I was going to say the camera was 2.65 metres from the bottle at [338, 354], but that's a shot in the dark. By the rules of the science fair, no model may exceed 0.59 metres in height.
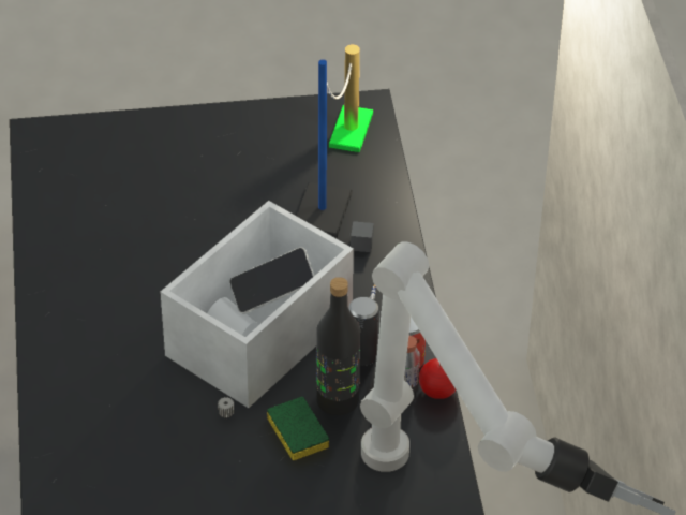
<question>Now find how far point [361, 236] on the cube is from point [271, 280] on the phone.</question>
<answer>The distance from point [271, 280] on the phone to point [361, 236] on the cube is 0.27 metres.</answer>
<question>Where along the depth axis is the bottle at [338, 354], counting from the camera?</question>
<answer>The distance from the camera to the bottle at [338, 354] is 3.65 metres.</answer>
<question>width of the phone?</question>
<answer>In reality, the phone is 0.07 metres wide.</answer>
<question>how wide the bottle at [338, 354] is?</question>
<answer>The bottle at [338, 354] has a width of 0.07 metres.</answer>
